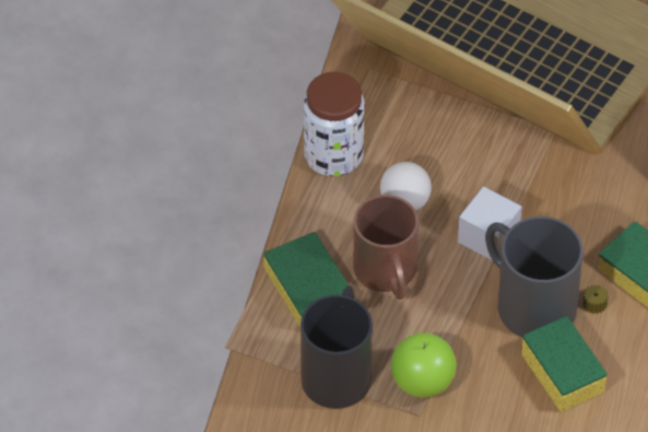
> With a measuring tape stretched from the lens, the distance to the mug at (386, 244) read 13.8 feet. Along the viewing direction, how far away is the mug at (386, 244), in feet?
13.8 feet
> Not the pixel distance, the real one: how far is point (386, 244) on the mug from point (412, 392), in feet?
0.7 feet
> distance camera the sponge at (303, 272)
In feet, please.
13.6 feet
